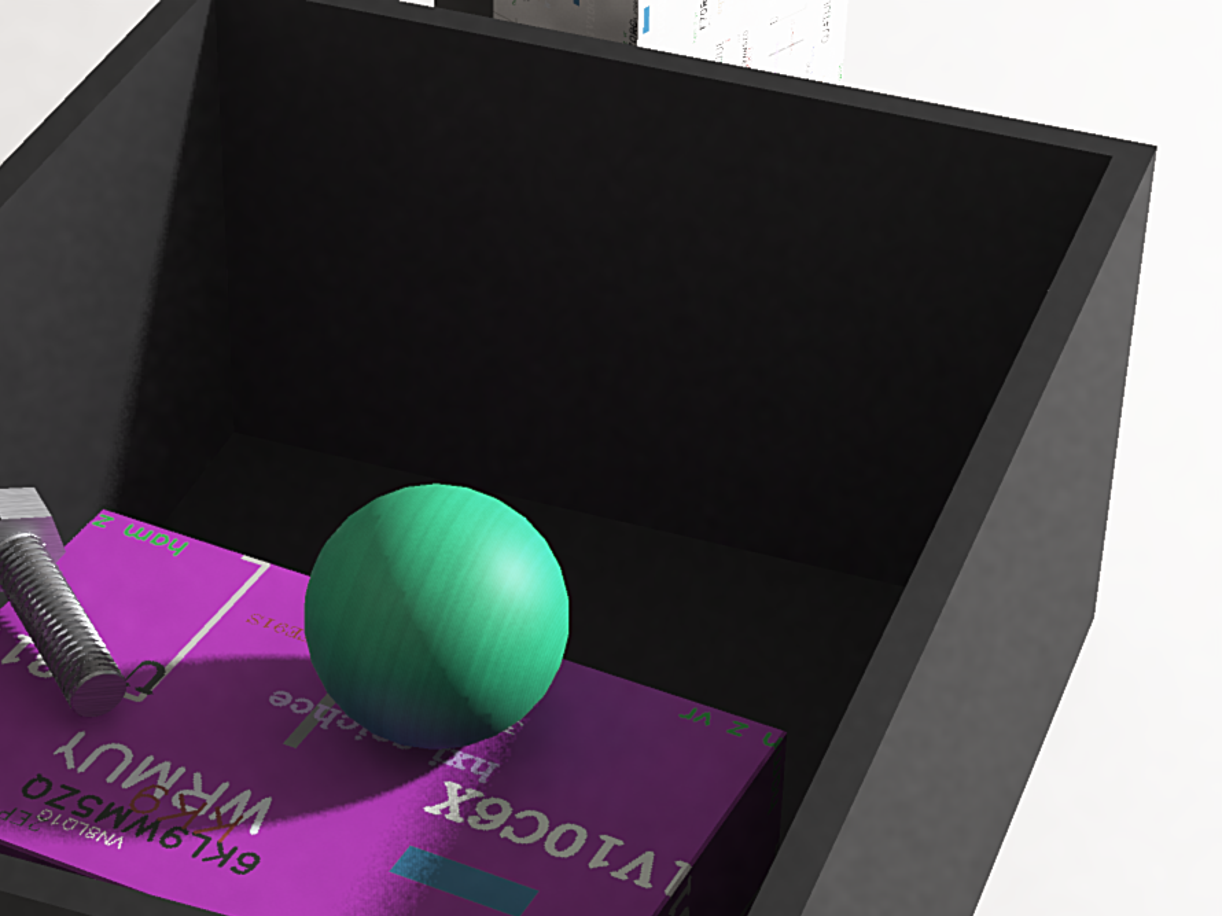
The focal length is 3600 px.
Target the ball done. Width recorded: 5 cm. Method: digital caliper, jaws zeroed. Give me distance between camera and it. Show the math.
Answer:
Physical size ≈ 5.0 cm (given)
Edge pixels: (305, 616), (567, 616)
Size in pixels = 567 - 305 = 262 px
Distance = focal length · physical size / size in pixels = 3600 · 5.0 / 262 = 68.7 cm
